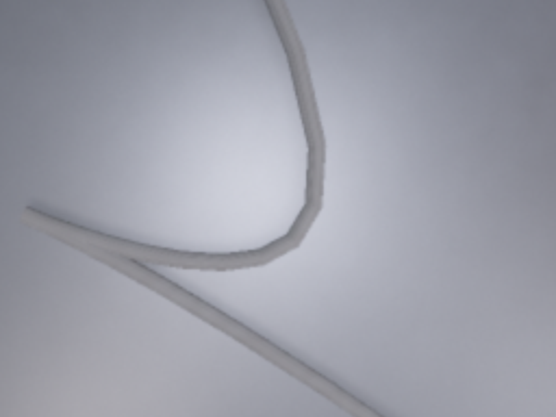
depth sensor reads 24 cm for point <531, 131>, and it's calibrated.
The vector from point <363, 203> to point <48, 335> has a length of 12.8 cm.
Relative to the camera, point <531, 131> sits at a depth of 24 cm.
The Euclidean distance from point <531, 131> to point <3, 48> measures 19.3 cm.
